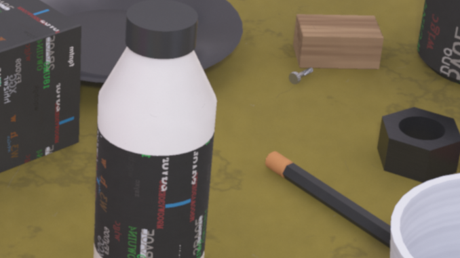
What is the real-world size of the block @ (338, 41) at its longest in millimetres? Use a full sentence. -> The true length of the block @ (338, 41), not its pixel size, is 52 millimeters.
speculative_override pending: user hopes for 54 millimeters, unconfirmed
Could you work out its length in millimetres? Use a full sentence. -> The longest visible dimension of the block @ (338, 41) is 52 millimeters.
